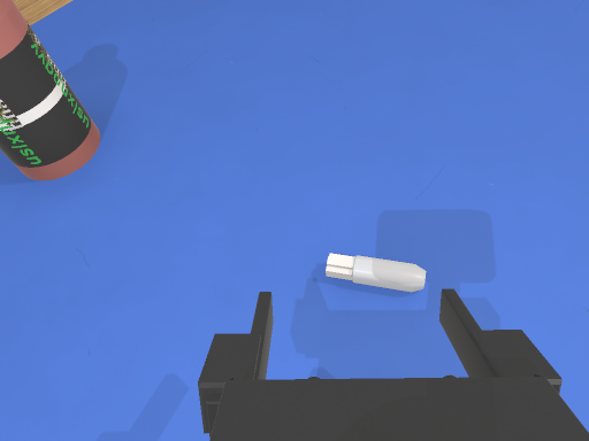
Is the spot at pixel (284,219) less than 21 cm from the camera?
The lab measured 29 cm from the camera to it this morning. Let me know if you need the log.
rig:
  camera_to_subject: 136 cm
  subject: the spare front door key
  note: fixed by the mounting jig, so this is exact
no
